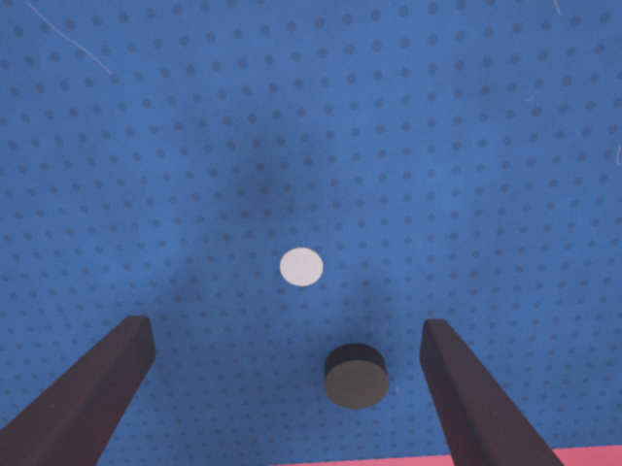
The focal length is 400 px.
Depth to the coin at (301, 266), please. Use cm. 23.8 centimetres
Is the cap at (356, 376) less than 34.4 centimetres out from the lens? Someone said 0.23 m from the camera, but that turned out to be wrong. yes
